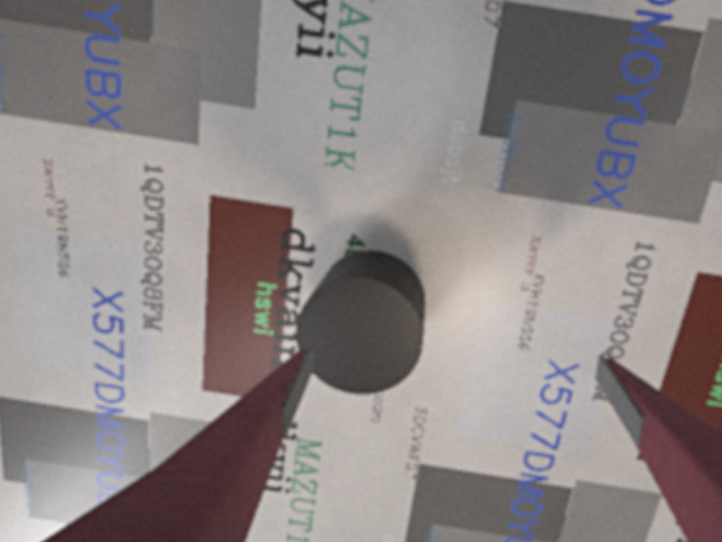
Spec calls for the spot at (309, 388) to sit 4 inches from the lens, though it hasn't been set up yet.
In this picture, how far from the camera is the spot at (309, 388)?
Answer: The camera is 8 inches from the spot at (309, 388).
